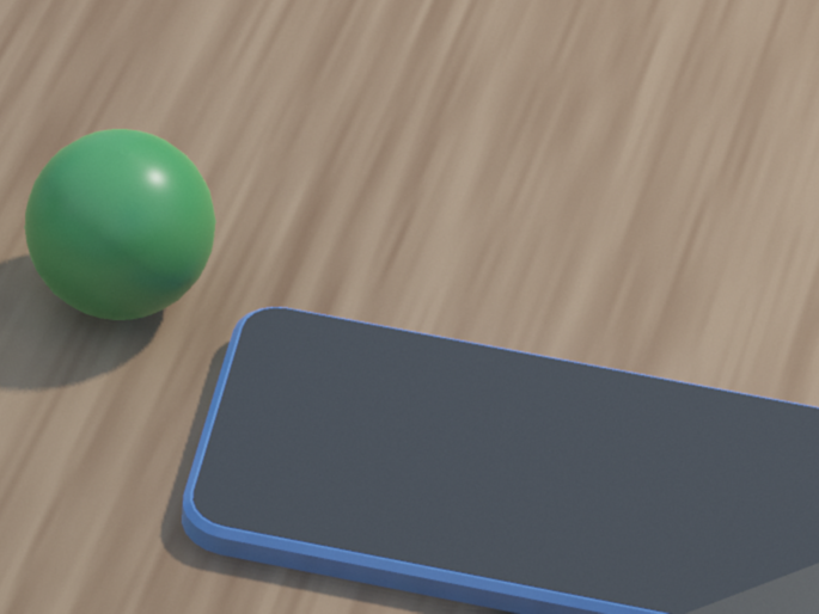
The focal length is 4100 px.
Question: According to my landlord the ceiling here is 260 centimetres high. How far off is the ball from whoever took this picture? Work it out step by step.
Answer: True size ≈ 4.2 cm
Edges: (25, 224), (214, 224)
Size in the image = 214 − 25 = 189 px
Distance from the camera = focal length × true size / size in the image = 4100 × 4.2 / 189 = 91.1 cm
